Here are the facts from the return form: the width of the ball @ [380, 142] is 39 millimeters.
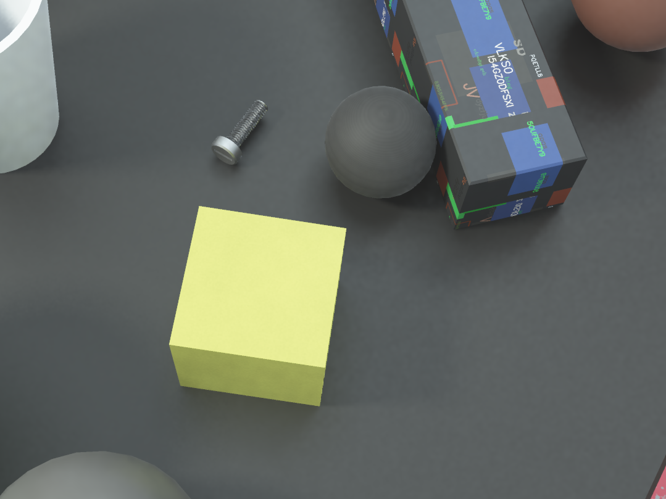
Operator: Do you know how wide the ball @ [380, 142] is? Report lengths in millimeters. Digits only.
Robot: 39
